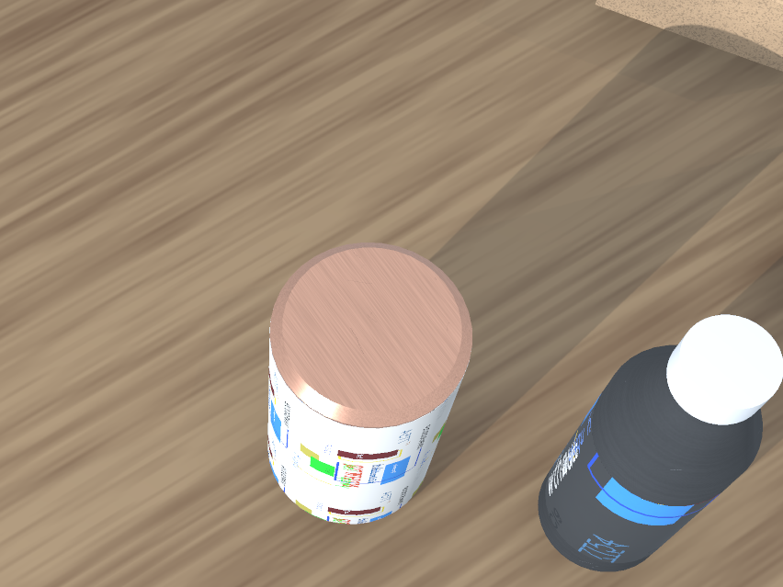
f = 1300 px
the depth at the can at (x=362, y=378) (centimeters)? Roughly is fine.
It's roughly 42 cm from the lens.
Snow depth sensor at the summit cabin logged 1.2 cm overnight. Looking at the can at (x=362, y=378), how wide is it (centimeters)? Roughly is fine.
6 cm or so.
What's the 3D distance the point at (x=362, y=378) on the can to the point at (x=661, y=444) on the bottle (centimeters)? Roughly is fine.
My estimate is 9 cm.
